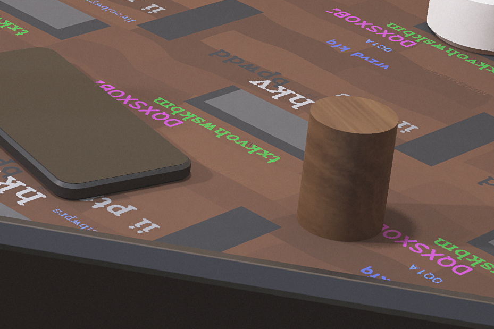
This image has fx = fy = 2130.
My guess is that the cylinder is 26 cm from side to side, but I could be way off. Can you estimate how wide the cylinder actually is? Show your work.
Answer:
Depth ≈ 95.6 cm
Endpoints: (303, 162), (389, 175)
Size in pixels = √((389 − 303)² + (175 − 162)²) = 87 px
Physical size = depth × size in pixels / focal length = 95.6 × 87 / 2130 = 3.9 cm
